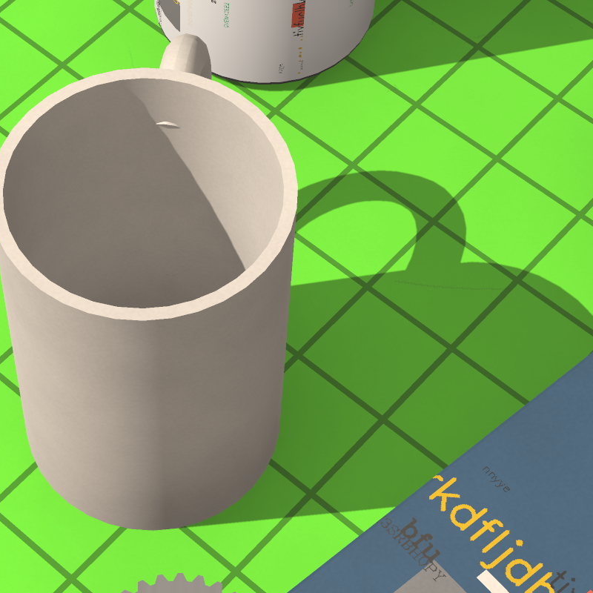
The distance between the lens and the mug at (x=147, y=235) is 48 cm.
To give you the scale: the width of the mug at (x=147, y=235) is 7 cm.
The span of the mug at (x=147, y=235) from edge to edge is 7 cm.
